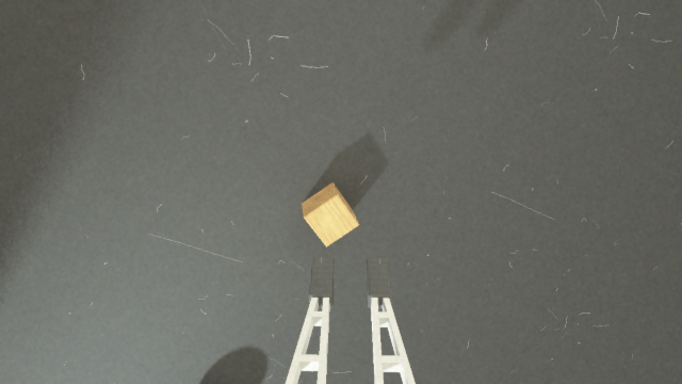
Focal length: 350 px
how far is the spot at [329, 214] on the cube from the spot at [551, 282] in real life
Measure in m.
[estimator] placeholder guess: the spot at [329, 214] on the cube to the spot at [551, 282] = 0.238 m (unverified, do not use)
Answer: 0.194
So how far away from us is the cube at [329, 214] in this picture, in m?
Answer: 0.199
